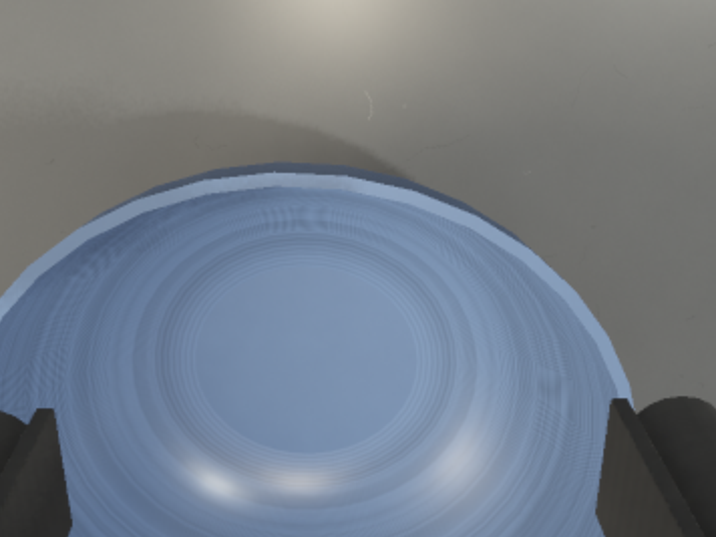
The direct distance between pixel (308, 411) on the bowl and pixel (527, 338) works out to 3 in.
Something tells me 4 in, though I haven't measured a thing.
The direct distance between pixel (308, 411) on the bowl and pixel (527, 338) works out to 3 in.
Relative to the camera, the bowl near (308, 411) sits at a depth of 11 in.
